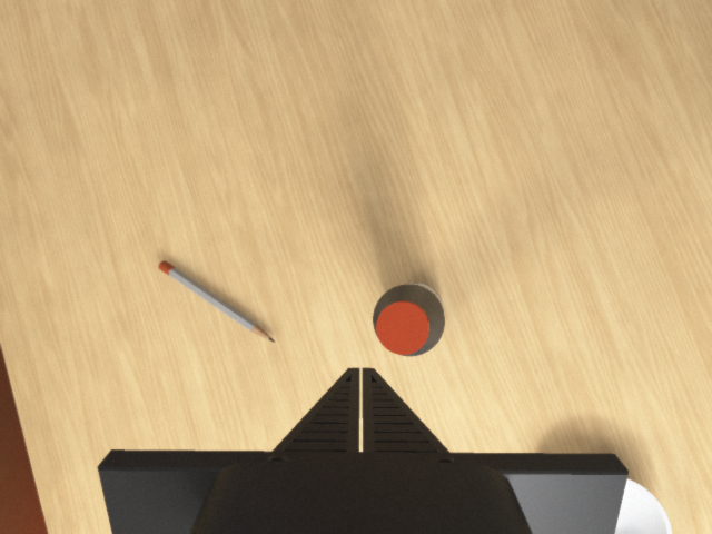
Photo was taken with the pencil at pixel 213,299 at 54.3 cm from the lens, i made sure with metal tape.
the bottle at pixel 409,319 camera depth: 30.8 cm
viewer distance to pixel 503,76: 49 cm
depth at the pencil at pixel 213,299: 54.3 cm
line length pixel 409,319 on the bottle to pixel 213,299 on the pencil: 32.8 cm
